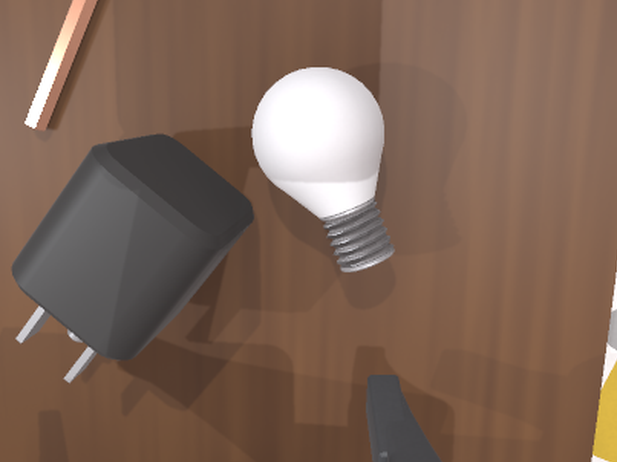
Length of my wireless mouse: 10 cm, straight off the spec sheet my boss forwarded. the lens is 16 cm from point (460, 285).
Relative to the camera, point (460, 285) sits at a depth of 16 cm.
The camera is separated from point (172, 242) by 12 cm.
